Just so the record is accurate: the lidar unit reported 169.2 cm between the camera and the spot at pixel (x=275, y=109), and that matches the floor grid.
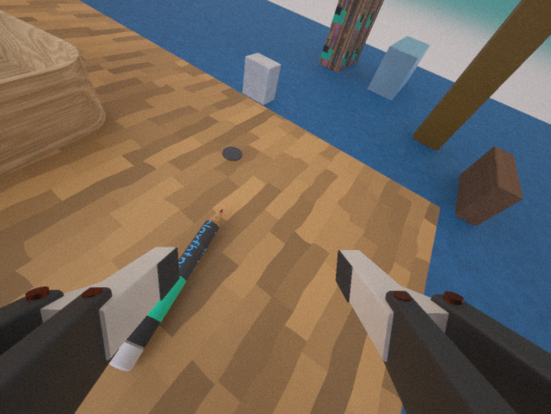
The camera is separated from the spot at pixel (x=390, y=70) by 213 cm.
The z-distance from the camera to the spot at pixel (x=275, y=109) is 169.2 cm.
